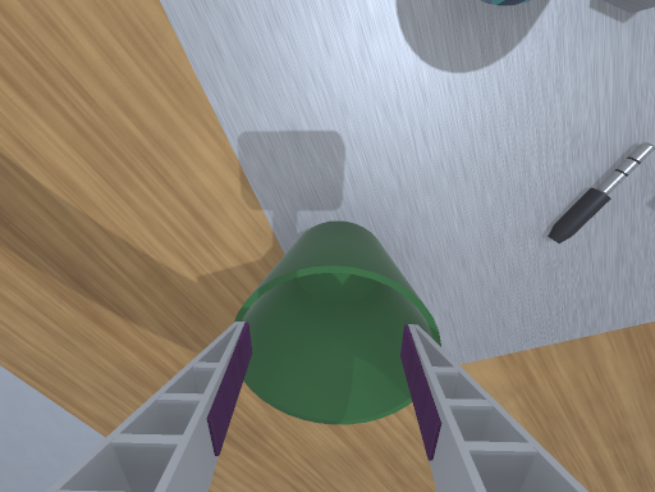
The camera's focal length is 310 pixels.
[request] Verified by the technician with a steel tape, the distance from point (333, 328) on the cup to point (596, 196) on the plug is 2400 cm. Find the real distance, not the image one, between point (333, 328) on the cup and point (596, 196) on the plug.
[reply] It looks closer to 16.8 cm, so I'd double-check that 2400 cm.
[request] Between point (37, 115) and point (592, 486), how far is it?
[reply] 53.8 cm
